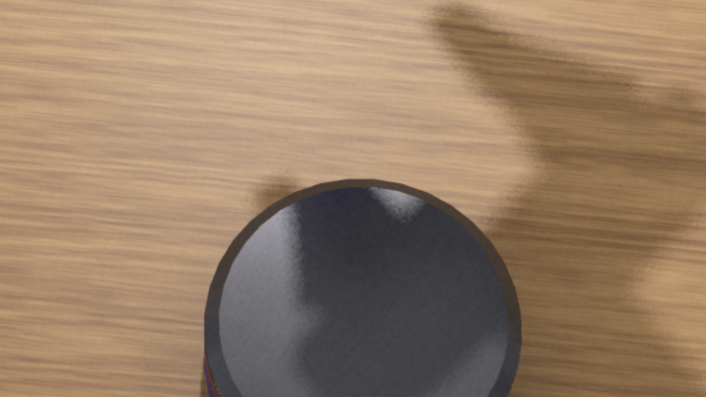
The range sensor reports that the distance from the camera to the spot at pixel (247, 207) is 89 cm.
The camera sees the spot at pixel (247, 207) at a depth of 89 cm.
